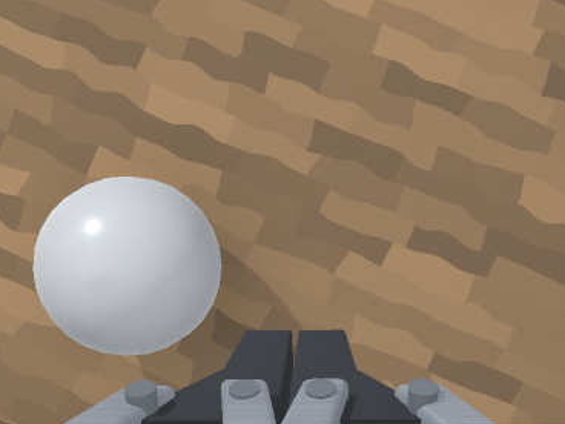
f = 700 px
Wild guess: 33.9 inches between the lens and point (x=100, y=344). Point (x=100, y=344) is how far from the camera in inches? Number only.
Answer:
9.9
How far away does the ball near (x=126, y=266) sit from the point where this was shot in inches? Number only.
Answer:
9.4
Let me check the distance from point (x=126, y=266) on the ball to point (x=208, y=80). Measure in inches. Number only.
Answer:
3.8
